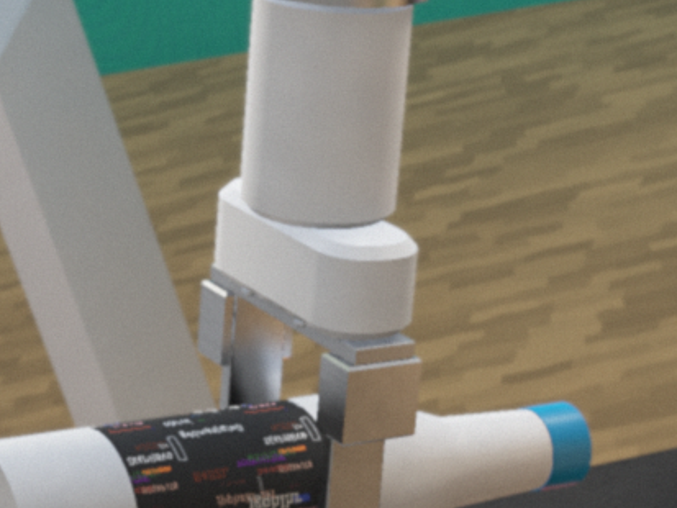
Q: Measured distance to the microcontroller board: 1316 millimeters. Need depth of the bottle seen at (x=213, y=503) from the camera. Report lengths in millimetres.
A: Roughly 850 millimeters.
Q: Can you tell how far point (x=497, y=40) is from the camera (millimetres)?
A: Roughly 4685 millimeters.
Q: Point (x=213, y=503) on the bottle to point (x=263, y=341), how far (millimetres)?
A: Roughly 82 millimeters.
